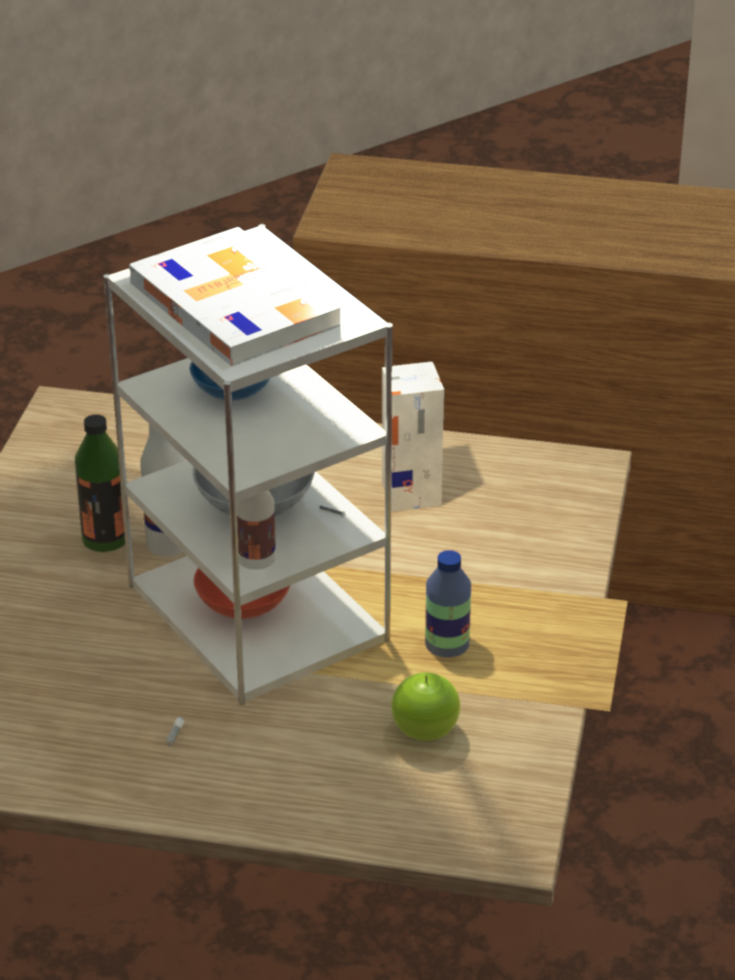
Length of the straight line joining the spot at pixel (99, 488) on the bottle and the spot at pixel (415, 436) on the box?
About 1.4 feet.

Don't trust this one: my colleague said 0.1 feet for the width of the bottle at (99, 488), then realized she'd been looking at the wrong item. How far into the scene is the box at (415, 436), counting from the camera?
About 10 feet.

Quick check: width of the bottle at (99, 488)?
About 0.2 feet.

